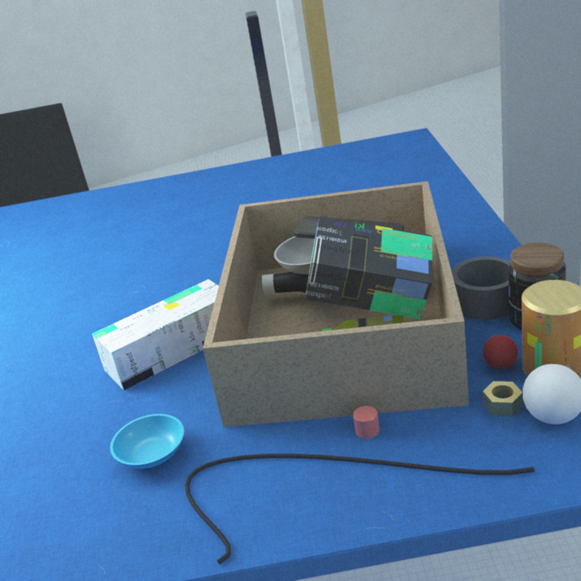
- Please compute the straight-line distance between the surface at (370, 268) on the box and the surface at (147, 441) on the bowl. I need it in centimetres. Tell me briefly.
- It's about 35.2 cm.
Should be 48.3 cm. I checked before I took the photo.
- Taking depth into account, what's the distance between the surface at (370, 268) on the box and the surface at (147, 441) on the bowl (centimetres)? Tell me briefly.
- You said it's 48.3 cm.
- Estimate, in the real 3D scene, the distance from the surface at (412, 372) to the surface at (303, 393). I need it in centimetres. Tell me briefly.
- It comes to 18 cm.
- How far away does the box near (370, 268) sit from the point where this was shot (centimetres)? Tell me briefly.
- 134.6 cm.
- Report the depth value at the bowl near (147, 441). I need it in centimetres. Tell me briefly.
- The camera is 130.9 cm from the bowl near (147, 441).
